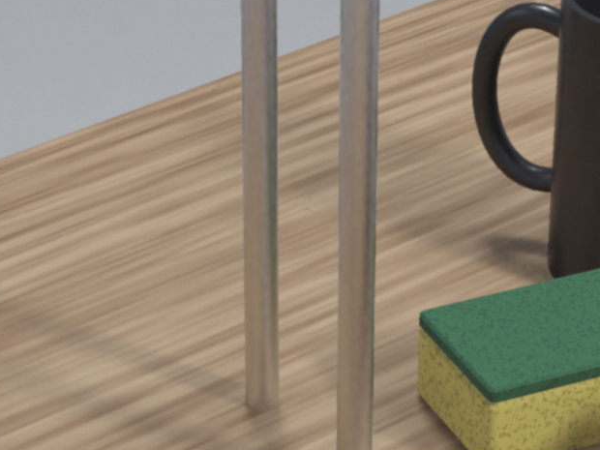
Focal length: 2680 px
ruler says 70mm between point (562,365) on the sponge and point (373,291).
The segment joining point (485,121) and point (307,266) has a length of 72mm.
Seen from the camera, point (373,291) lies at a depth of 696mm.
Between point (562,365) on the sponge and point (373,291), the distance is 70mm.
